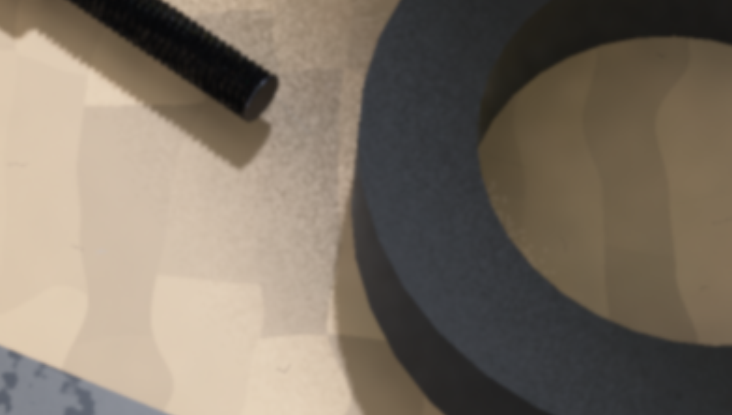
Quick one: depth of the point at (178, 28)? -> 0.563 m
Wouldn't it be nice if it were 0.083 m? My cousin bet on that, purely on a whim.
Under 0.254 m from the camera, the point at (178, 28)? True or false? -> False
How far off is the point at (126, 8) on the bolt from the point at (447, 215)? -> 0.074 m
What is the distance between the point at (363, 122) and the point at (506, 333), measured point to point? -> 0.046 m
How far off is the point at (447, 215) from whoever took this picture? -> 0.532 m
